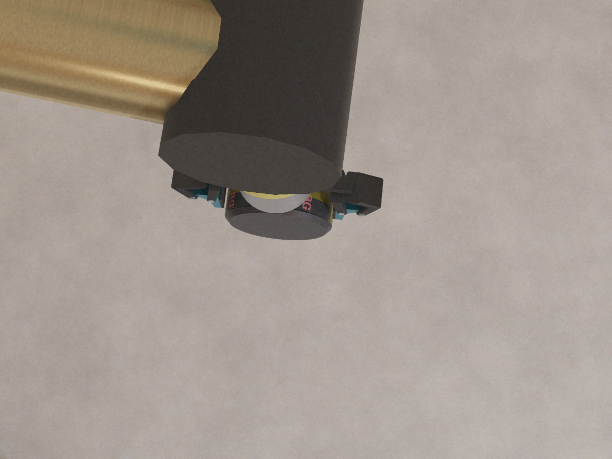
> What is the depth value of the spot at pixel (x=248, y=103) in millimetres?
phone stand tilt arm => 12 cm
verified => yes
544
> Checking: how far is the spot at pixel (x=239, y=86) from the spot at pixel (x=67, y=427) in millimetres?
648
